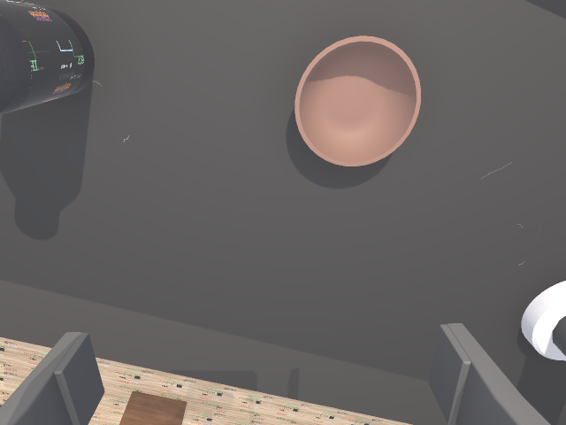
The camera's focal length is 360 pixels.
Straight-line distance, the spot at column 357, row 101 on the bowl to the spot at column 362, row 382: 30.3 cm.
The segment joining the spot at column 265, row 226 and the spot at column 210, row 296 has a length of 9.1 cm.
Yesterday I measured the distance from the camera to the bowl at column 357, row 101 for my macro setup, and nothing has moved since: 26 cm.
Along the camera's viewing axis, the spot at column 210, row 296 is 33.8 cm out.
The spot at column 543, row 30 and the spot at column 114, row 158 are 32.1 cm apart.
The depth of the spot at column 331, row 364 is 38.2 cm.
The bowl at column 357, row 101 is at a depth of 26 cm.
